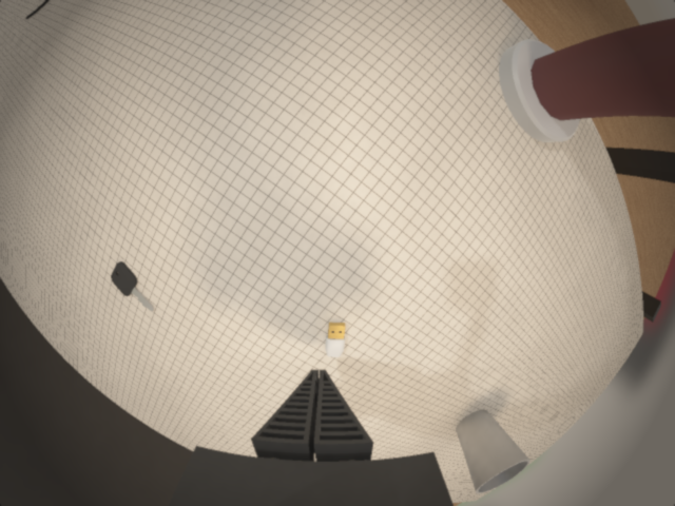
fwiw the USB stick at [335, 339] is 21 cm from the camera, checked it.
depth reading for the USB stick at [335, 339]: 21 cm
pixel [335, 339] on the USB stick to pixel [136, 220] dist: 20 cm
